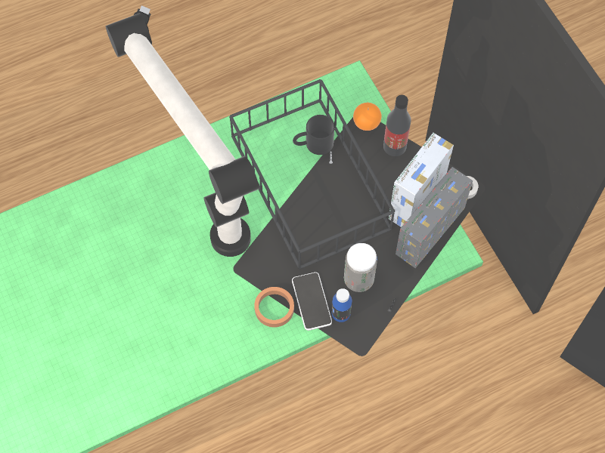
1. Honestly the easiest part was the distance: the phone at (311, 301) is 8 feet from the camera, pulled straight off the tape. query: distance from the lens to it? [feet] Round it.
8 feet
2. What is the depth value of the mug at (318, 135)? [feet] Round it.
9 feet
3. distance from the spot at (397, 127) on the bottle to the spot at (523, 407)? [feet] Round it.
3 feet
